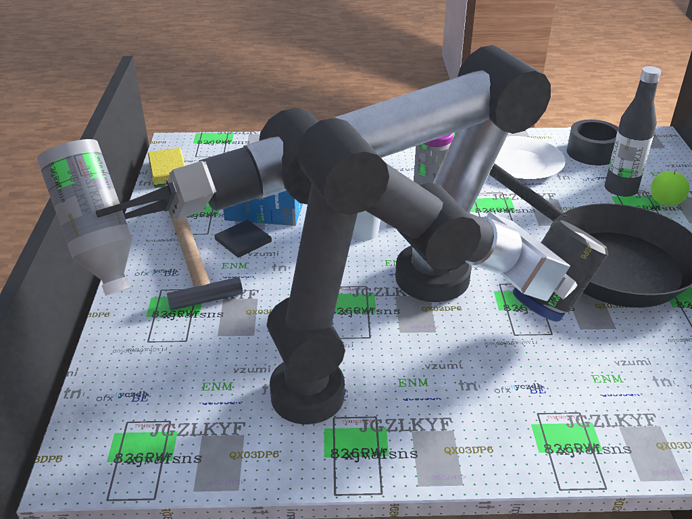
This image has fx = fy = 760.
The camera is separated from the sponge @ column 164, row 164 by 56 in.
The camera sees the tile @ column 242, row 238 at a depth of 50 in.
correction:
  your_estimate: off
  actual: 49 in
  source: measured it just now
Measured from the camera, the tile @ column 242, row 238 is 49 in away.
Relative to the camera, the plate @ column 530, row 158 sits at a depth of 58 in.
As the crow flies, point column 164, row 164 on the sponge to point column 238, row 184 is 22 in.
